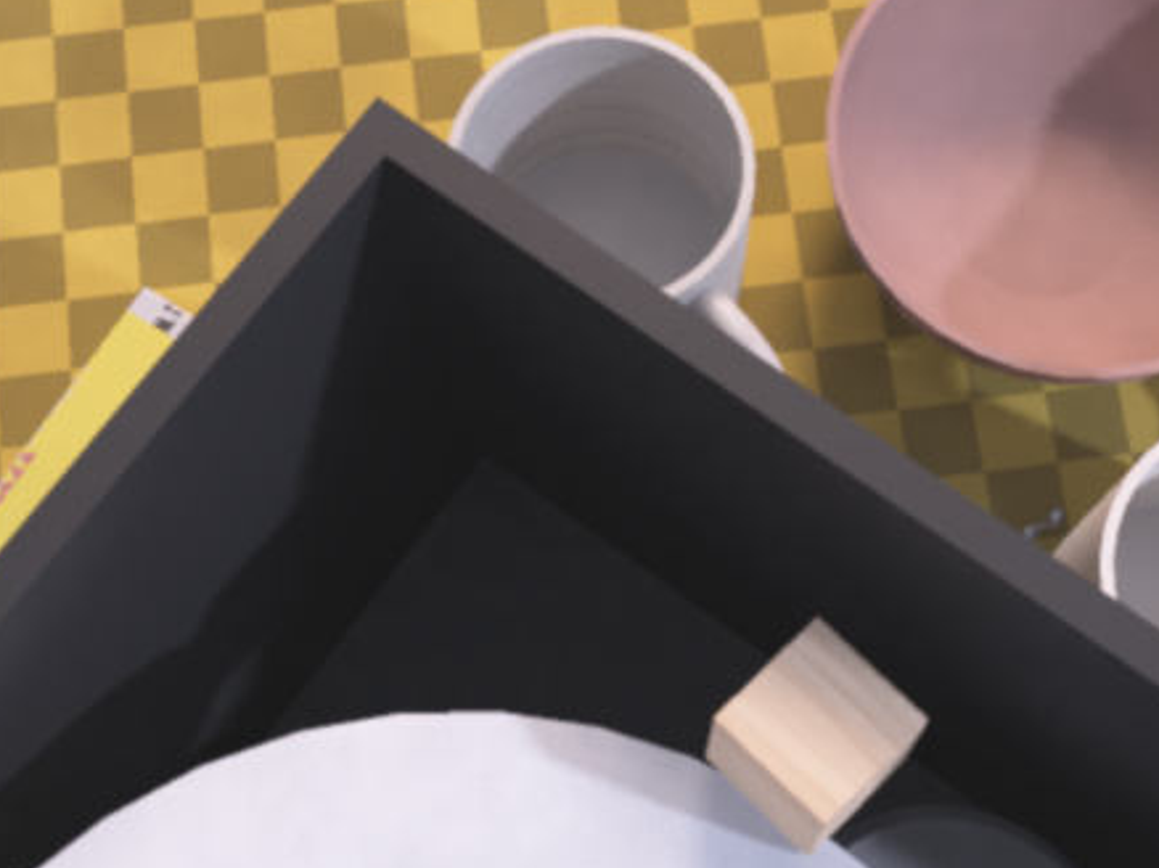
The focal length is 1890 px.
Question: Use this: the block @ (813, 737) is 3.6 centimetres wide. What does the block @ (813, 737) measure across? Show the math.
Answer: Physical span ≈ 3.6 cm (from the question)
There's nothing to calculate: the width is 3.6 cm.
